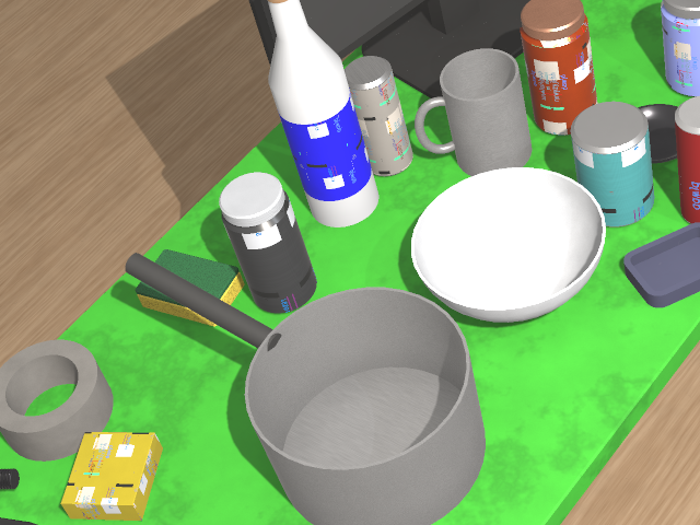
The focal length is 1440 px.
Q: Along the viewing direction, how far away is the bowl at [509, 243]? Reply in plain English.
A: The bowl at [509, 243] has a depth from the camera of 1.47 meters.
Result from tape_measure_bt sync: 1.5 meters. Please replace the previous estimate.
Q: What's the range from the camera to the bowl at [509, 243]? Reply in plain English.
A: The depth of the bowl at [509, 243] is 1.5 meters.
